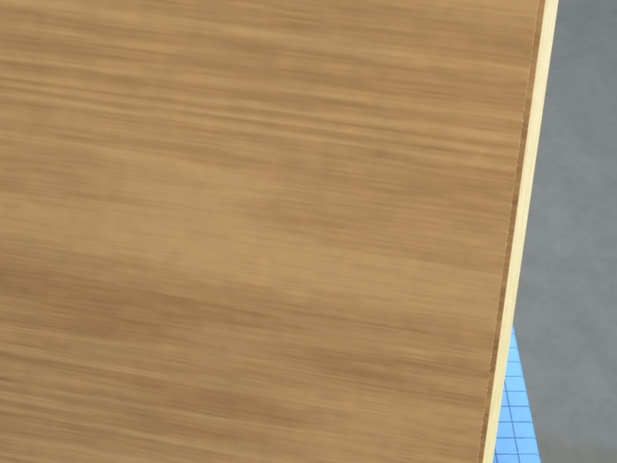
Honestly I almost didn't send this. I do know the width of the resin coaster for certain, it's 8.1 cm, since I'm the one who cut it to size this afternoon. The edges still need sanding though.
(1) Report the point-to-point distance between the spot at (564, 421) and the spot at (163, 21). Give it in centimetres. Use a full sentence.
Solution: The straight-line distance between the spot at (564, 421) and the spot at (163, 21) is 164.3 cm.
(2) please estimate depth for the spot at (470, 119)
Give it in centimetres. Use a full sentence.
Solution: The camera is separated from the spot at (470, 119) by 57.1 cm.
